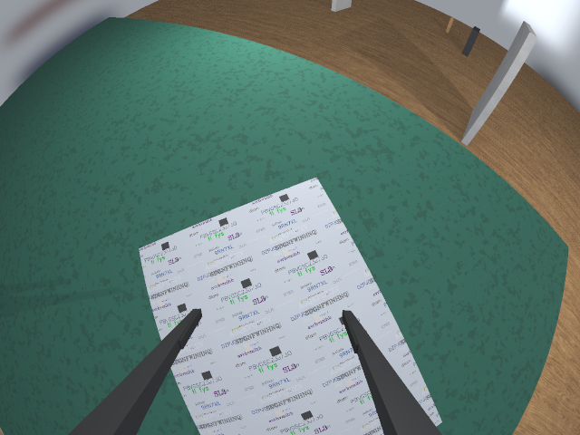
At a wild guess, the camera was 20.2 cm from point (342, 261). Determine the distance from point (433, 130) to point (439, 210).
Approx. 13.4 cm
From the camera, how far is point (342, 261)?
Approx. 23.3 cm
